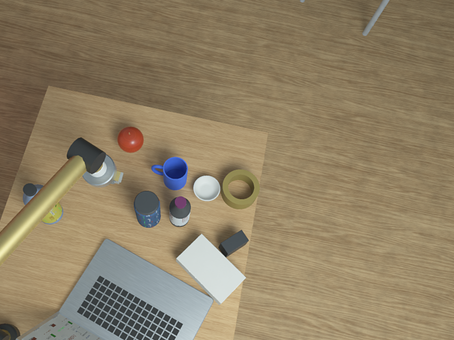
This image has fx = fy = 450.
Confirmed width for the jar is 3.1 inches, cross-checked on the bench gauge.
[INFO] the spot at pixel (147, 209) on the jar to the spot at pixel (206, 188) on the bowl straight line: 11.7 inches.
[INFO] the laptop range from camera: 58.3 inches.
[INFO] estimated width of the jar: 3.1 inches.
